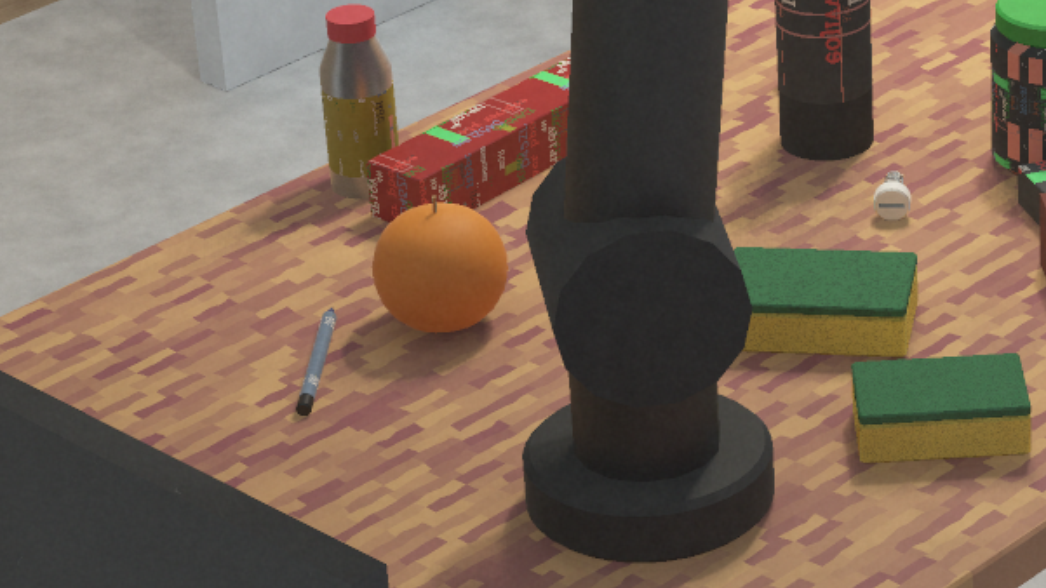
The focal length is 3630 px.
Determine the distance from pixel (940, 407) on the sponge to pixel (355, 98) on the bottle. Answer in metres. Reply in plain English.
The segment joining pixel (940, 407) on the sponge and pixel (355, 98) on the bottle has a length of 0.48 m.
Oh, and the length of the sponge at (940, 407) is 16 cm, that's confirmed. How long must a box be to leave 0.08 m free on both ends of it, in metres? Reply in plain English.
It works out to 0.32 m.
